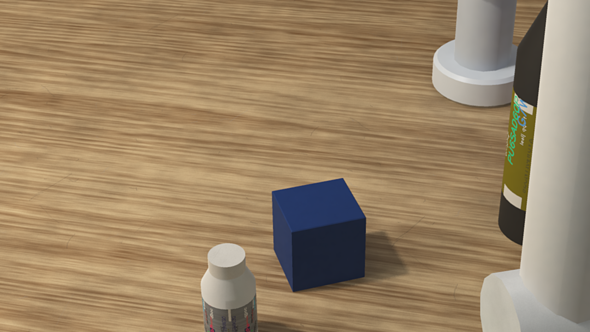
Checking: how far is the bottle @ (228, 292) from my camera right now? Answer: about 884 millimeters
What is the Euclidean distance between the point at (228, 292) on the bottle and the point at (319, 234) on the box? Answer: about 113 millimeters
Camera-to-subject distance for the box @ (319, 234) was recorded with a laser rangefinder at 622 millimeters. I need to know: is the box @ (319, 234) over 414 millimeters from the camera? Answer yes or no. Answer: yes
